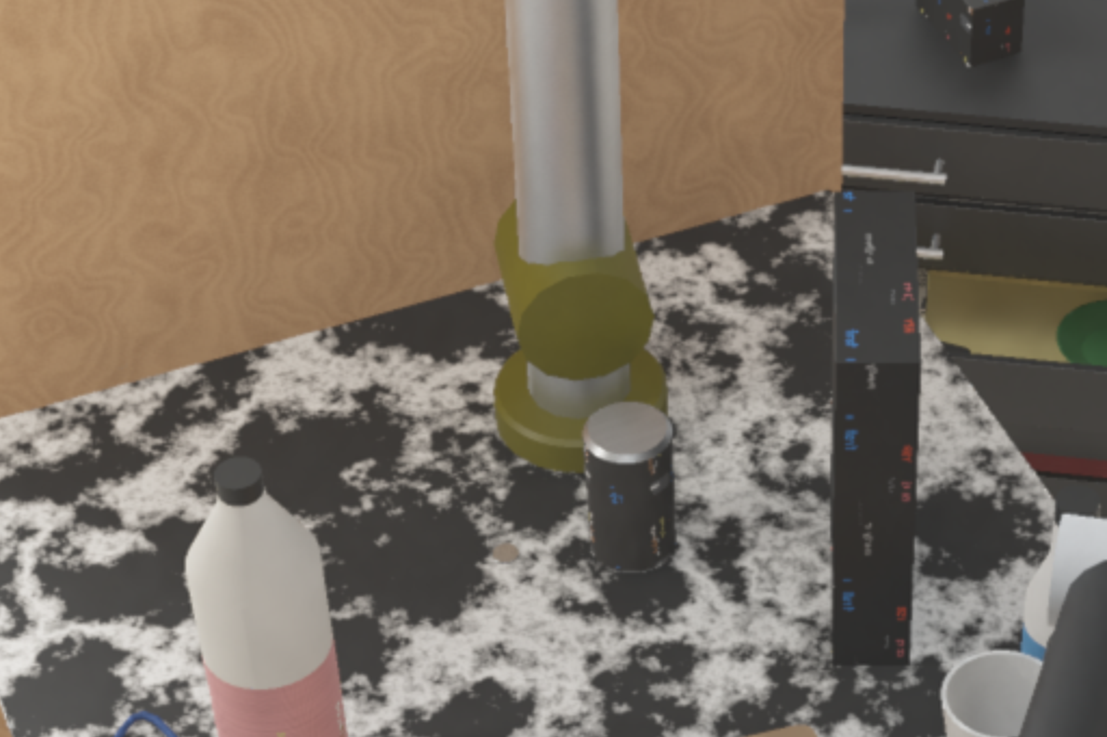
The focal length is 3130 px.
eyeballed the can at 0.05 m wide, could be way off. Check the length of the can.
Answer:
roughly 0.13 m
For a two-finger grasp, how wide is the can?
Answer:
roughly 0.06 m
